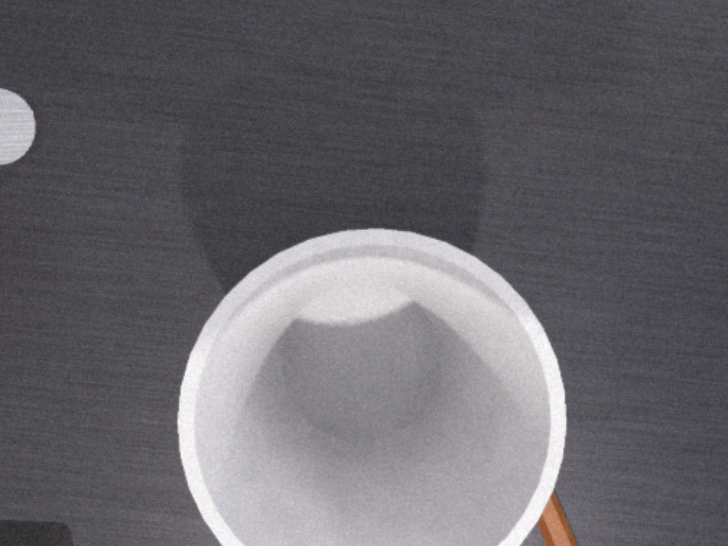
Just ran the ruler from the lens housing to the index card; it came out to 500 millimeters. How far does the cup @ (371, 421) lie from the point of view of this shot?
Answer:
250 millimeters.
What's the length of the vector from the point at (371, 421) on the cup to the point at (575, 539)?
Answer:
73 millimeters.
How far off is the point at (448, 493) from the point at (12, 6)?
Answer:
183 millimeters.
